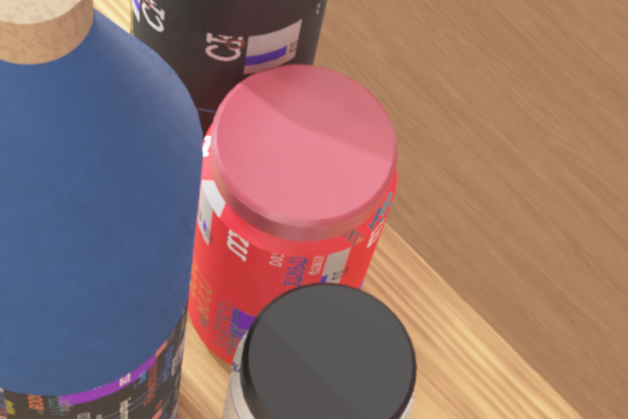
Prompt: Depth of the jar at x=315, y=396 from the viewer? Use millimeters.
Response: 458 mm

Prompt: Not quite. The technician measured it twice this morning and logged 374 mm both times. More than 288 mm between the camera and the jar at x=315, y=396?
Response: Yes

